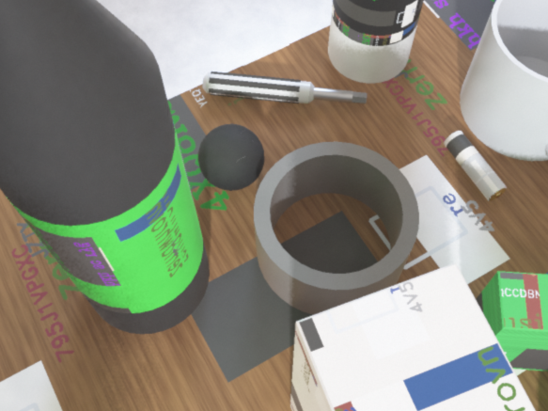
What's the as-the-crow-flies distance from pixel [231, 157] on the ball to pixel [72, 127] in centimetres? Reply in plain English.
It comes to 19cm.
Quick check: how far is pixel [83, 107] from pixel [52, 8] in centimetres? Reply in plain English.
It's about 3.3cm.
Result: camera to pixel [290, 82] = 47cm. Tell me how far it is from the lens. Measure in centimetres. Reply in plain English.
Using the given value, 47cm.
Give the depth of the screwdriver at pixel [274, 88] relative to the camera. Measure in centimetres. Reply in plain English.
The camera is 46.8cm from the screwdriver at pixel [274, 88].
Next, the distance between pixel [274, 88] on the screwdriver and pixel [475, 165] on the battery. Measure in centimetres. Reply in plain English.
I get 14.8cm.
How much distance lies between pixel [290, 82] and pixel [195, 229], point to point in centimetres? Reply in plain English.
I get 16.4cm.
